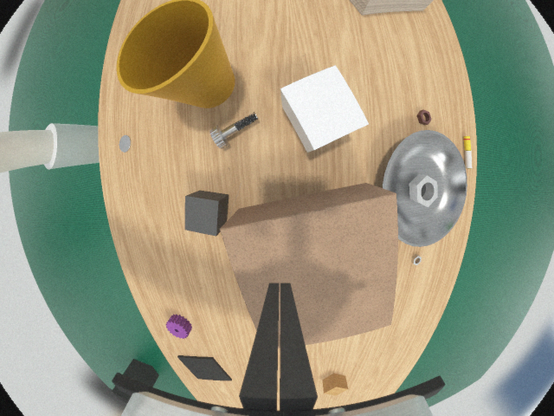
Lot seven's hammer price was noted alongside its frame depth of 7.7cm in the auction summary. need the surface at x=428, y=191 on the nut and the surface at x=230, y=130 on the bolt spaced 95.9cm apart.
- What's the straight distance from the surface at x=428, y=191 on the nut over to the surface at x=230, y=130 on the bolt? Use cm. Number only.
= 23.4
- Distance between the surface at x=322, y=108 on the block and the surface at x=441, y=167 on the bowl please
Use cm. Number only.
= 17.8
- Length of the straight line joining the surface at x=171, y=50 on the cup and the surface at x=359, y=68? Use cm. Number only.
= 19.7
